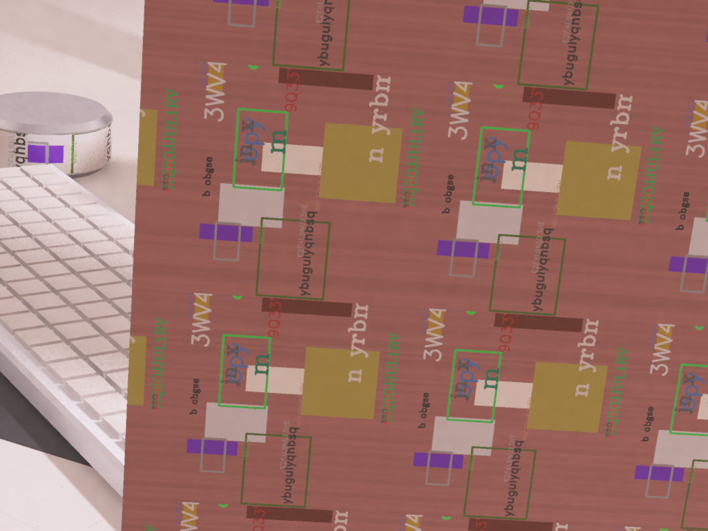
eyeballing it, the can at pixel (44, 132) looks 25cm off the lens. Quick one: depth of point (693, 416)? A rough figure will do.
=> Point (693, 416) sits about 49cm away.
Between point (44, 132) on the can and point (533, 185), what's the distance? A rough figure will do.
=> Approximately 60cm.
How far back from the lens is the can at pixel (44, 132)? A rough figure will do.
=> About 101cm from the camera.
